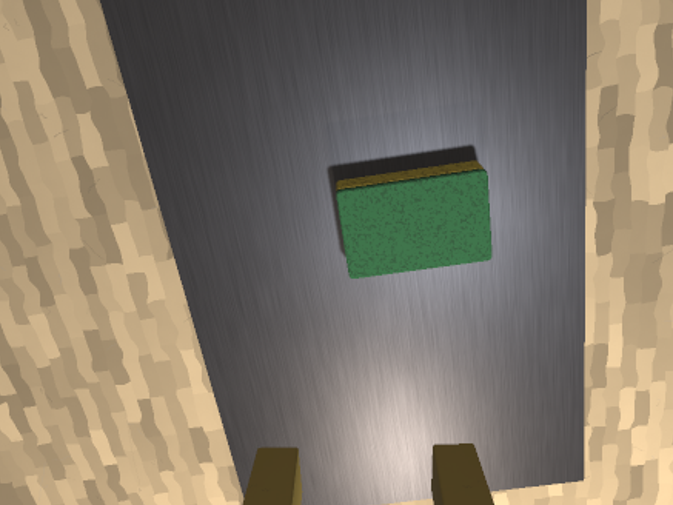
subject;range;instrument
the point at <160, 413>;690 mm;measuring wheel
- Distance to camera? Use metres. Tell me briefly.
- Based on your figure, 0.69 m.
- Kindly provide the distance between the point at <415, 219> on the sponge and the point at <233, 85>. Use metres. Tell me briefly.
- Straight line: 0.208 m.
